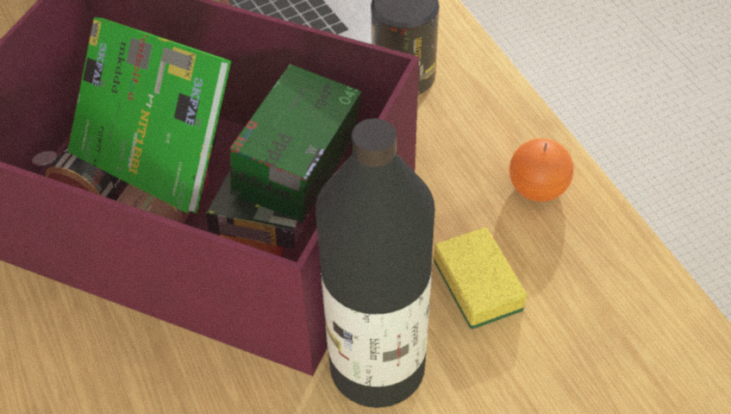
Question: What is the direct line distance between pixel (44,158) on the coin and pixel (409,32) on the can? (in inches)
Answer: About 15.7 in.

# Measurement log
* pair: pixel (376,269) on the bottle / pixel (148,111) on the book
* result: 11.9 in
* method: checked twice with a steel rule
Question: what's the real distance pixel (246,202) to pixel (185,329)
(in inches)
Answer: About 5.4 in.

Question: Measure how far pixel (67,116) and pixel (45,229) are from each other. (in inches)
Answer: About 8.6 in.

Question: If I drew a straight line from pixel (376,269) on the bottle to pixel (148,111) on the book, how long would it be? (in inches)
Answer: 11.9 in.

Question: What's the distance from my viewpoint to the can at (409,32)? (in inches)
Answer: About 41 in.

